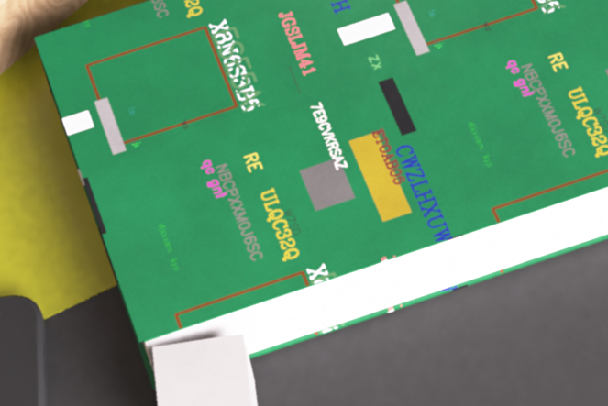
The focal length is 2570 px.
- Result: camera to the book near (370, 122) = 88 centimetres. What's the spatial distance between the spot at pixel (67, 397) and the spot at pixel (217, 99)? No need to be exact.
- approximately 12 centimetres
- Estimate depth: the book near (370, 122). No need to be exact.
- 88 centimetres
